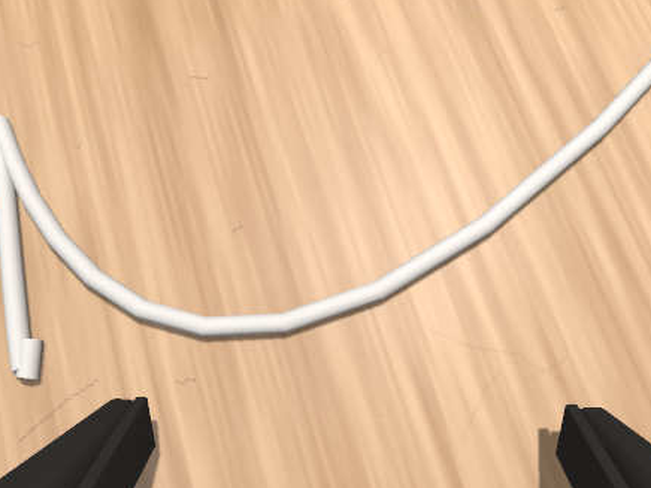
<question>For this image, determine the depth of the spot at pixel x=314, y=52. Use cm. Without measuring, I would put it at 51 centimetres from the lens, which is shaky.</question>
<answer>About 14.8 centimetres.</answer>
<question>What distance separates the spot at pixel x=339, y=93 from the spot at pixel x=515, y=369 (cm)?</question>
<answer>About 8.4 centimetres.</answer>
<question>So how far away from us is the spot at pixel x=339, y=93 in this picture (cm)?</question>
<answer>About 14.4 centimetres.</answer>
